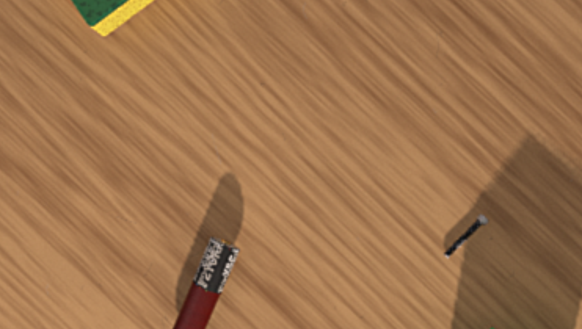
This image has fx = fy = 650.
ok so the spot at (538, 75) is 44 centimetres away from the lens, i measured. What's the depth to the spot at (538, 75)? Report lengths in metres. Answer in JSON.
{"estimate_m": 0.44}

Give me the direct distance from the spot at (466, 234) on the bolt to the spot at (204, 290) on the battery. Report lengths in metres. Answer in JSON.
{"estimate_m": 0.171}

